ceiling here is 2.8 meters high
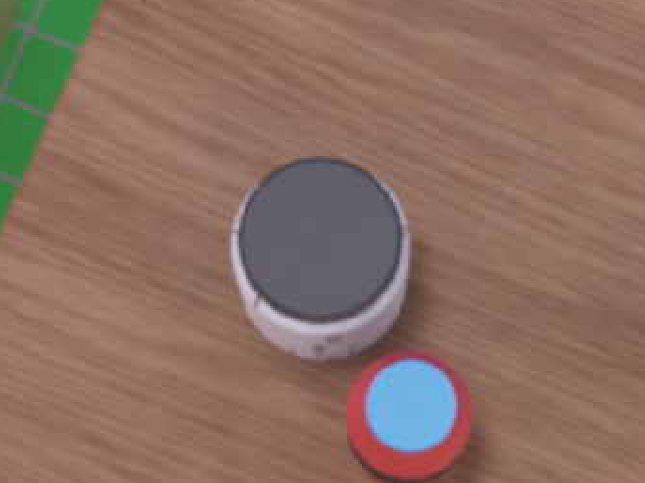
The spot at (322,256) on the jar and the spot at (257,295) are 0.03 meters apart.
